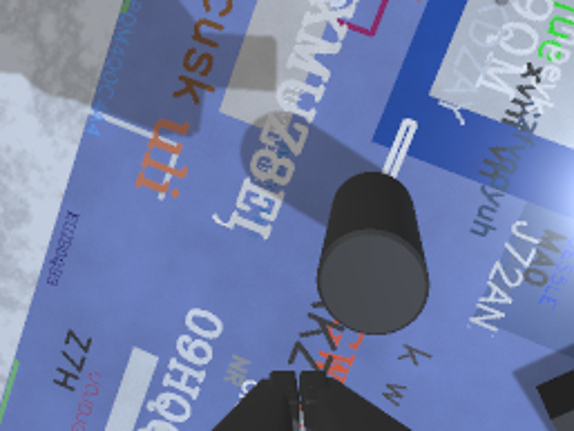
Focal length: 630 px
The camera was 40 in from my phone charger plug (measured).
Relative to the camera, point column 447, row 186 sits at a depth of 10.3 in.
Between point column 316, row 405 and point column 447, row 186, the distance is 5.7 in.
